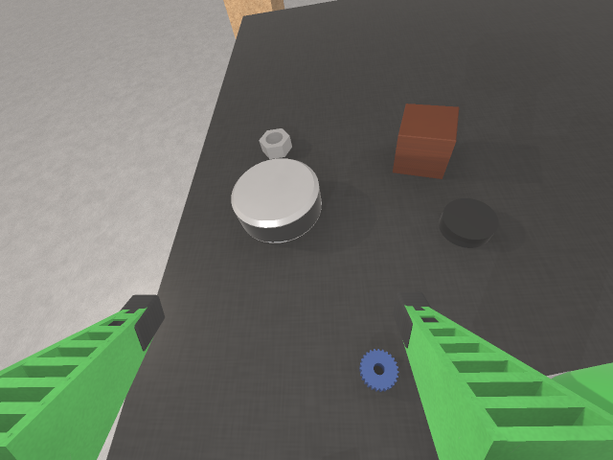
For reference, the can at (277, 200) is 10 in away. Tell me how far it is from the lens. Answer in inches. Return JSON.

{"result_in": 10}

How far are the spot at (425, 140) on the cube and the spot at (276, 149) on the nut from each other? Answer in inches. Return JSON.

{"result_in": 6}

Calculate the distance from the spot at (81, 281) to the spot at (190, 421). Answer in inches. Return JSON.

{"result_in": 45}

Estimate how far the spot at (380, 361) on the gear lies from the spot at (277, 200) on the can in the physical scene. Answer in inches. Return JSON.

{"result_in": 6}

